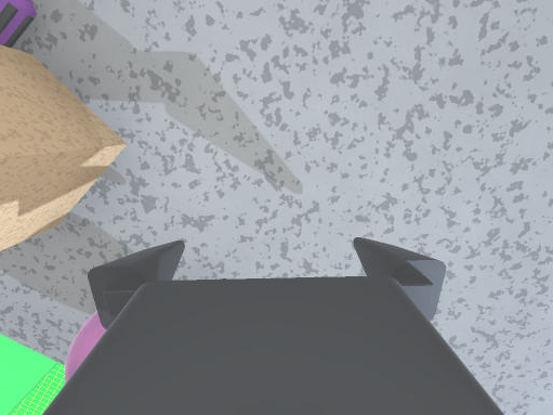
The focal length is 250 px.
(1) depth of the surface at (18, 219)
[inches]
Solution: 4.9
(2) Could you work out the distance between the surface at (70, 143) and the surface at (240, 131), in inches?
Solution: 3.3
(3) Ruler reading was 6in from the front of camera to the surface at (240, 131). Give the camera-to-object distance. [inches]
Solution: 6
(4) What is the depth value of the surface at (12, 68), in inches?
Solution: 4.7
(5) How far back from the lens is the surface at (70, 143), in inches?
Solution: 4.6
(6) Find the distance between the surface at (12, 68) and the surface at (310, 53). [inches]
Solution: 5.7
